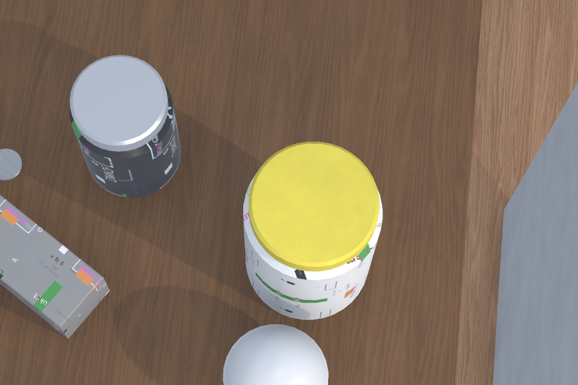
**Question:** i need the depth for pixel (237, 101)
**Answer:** About 95.6 cm.

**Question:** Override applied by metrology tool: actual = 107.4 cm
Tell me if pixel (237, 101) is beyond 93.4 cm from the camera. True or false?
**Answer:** True.

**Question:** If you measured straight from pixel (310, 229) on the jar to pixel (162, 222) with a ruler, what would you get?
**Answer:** It comes to 19.4 cm.

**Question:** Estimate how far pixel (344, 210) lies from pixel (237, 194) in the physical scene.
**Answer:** It comes to 18 cm.

